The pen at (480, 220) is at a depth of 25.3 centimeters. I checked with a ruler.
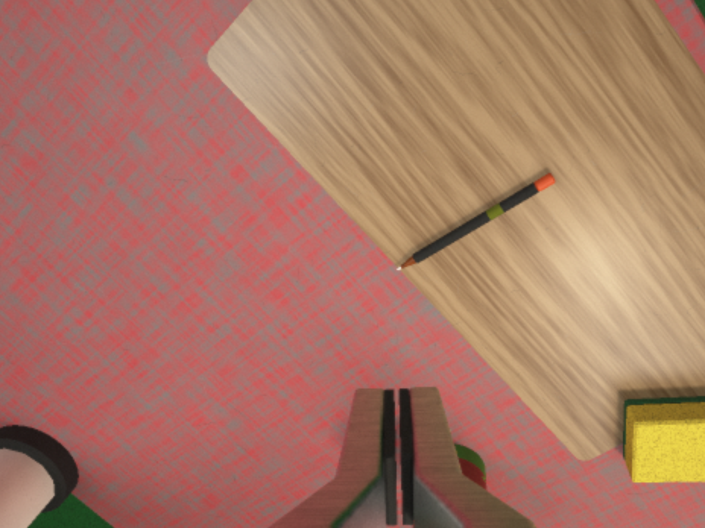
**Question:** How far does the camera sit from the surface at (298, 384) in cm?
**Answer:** 31.9 centimeters

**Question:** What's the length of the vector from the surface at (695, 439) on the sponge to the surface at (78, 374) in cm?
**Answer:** 35.2 centimeters

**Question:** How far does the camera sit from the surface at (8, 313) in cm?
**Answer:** 33.6 centimeters

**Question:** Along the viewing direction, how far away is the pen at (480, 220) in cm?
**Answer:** 25.3 centimeters

